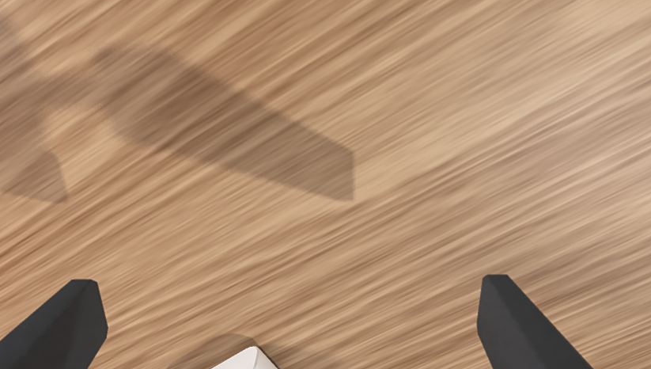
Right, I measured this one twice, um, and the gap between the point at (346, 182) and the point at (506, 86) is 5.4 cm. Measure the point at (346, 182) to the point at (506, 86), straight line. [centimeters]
5.4 cm
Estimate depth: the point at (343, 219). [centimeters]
14.8 cm
